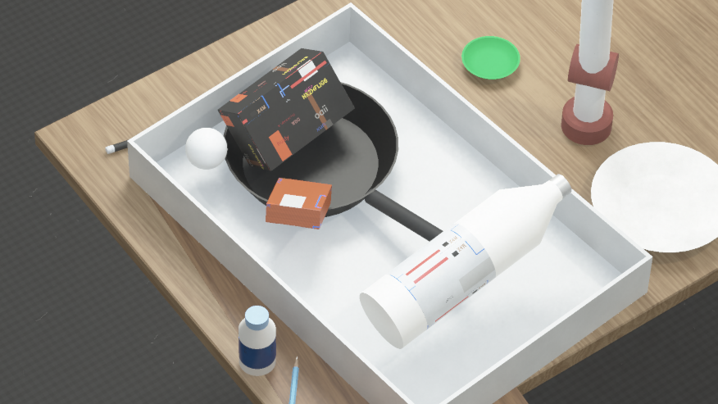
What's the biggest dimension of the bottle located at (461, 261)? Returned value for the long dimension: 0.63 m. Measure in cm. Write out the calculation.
Physical size = 63.0 cm (given)
Answer: 63.0 cm
